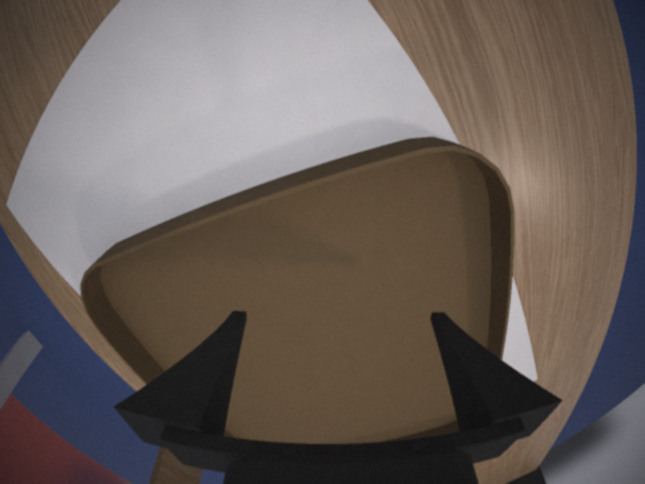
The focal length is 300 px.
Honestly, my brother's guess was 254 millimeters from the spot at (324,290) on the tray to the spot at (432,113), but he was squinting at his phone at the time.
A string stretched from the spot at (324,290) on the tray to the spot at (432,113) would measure 116 millimeters.
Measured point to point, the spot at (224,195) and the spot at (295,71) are 73 millimeters apart.
